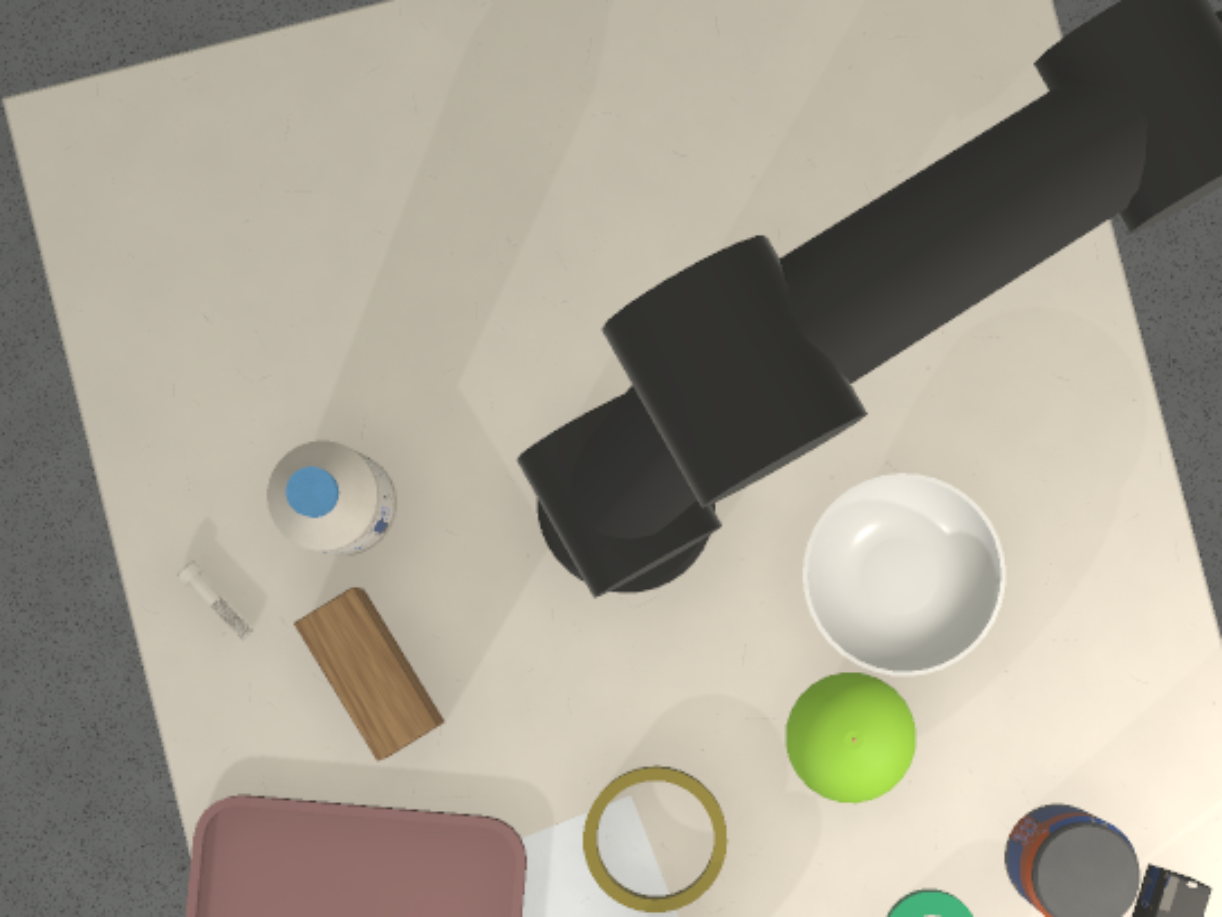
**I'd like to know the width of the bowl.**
About 0.13 m.

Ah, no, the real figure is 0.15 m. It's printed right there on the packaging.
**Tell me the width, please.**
It's 0.15 m, as stated.

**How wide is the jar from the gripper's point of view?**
0.08 m wide.

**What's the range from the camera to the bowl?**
1.94 m from the camera.

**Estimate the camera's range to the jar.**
The depth is 1.78 m.

